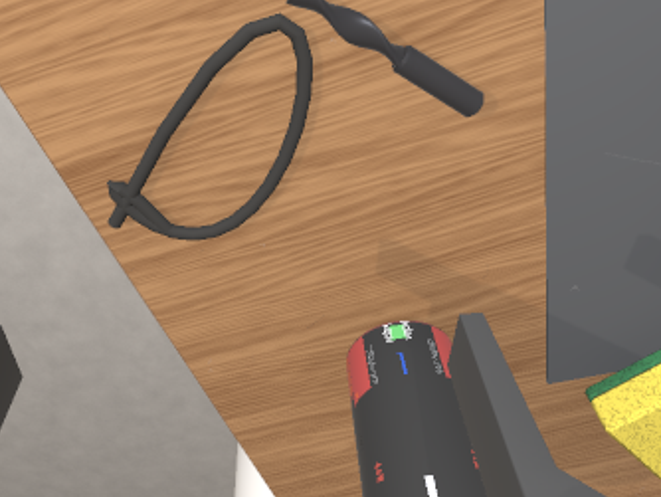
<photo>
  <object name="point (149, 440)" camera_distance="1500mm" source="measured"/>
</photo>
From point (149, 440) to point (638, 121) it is 1507mm.
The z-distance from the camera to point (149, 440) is 1500mm.
